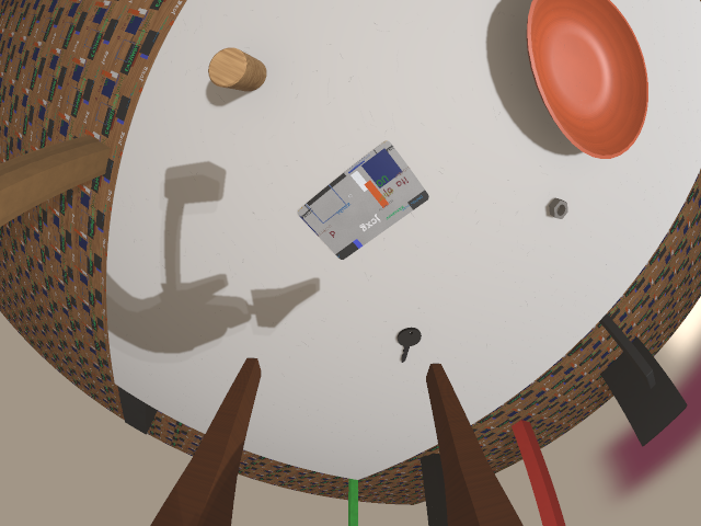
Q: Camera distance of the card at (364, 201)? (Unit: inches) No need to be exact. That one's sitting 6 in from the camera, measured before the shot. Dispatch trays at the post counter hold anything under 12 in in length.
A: 6 in.
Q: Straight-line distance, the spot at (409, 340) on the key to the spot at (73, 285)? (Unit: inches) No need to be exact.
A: Approximately 77 in.
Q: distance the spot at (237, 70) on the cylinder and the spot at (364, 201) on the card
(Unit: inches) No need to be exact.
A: Approximately 4 in.
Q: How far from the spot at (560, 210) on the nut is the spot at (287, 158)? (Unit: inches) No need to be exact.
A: Approximately 7 in.
